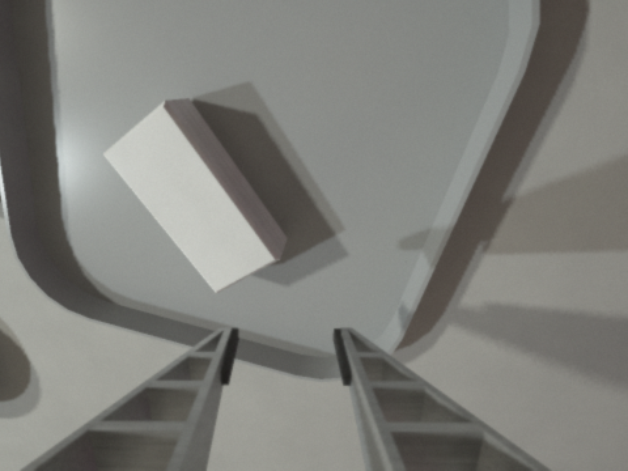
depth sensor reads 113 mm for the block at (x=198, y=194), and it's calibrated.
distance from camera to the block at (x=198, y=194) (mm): 113
